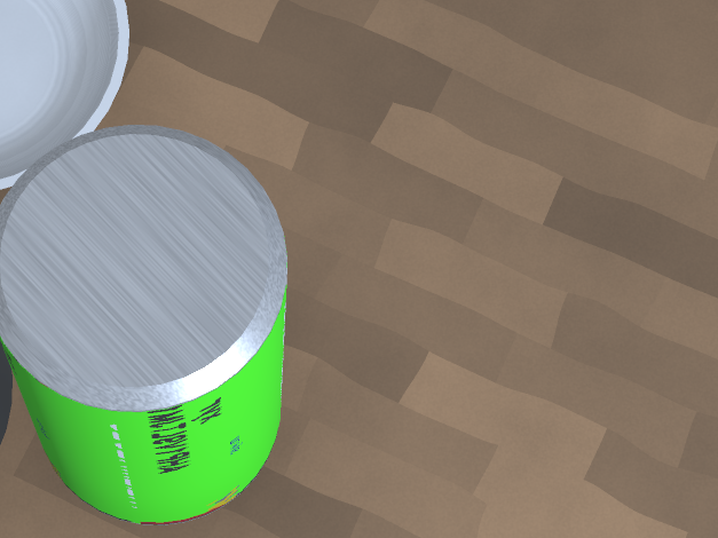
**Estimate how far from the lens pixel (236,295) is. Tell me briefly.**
Estimated at 0.426 metres.

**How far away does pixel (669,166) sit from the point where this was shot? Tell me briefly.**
It's about 0.574 metres away.

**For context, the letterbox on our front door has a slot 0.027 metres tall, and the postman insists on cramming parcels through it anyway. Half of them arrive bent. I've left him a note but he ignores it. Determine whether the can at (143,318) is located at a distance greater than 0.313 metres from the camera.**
yep

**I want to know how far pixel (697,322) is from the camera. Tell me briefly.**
Close to 0.559 metres.

